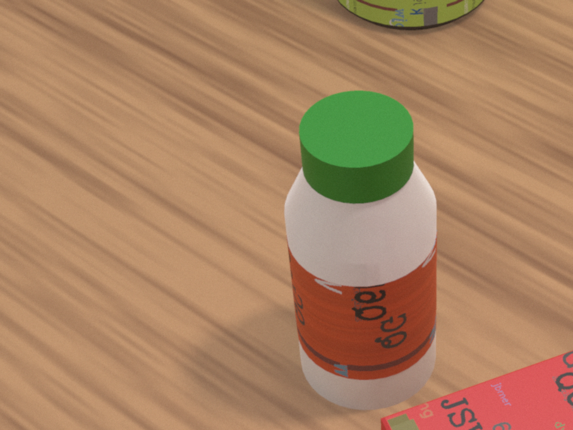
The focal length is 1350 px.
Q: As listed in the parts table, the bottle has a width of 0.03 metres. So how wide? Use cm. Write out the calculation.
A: True size ~ 3.0 cm (as stated)
So the width is 3.0 cm.
